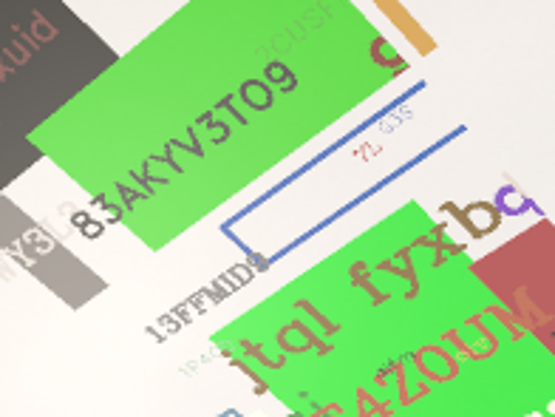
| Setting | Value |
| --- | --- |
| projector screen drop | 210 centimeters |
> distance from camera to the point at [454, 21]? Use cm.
16.2
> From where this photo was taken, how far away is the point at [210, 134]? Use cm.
17.2
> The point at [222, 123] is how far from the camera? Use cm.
17.2
